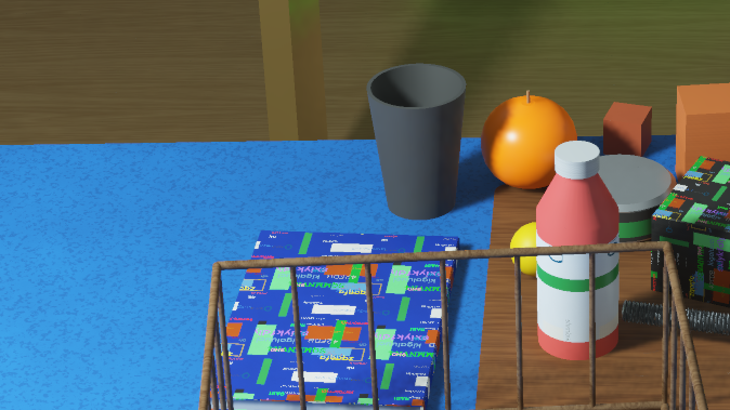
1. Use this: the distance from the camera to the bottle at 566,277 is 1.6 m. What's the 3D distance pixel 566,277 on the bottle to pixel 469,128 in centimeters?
about 190 cm
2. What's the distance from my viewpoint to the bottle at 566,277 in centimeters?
160 cm
